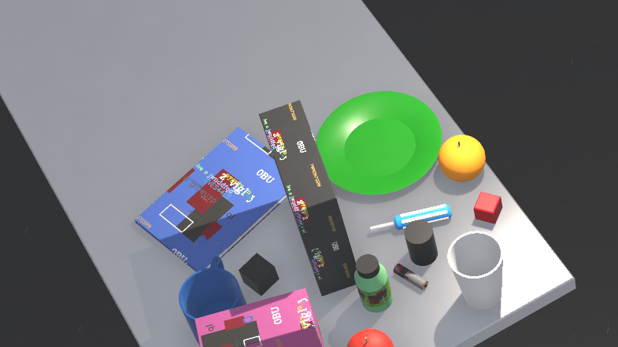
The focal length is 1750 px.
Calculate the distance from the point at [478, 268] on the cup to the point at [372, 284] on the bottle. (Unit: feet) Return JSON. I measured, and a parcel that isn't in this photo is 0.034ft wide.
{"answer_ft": 0.5}

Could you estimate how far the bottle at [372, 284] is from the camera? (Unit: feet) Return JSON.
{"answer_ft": 7.5}

